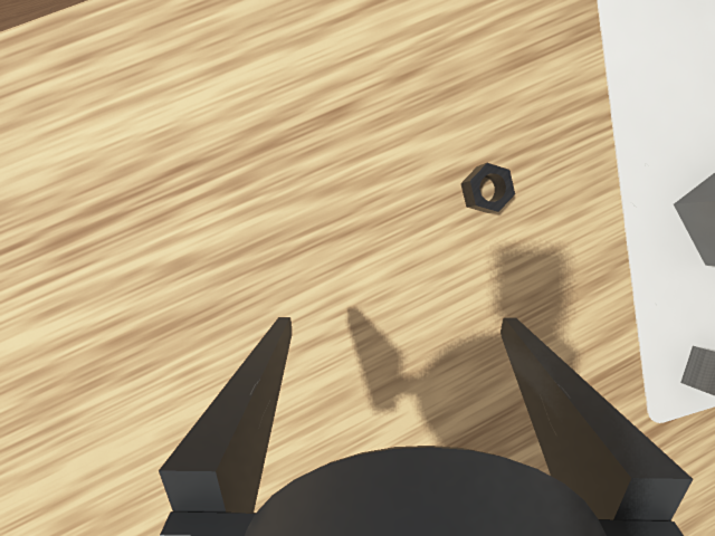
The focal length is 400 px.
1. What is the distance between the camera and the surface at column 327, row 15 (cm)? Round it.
The surface at column 327, row 15 sits about 22 cm away.
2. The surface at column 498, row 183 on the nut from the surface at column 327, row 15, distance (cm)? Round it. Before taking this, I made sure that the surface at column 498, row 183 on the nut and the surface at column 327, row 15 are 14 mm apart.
It looks closer to 14 cm, so I'd double-check that 14 mm.
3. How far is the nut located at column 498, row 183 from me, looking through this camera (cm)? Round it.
It's about 24 cm away.
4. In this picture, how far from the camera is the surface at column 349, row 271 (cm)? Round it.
Depth: 24 cm.
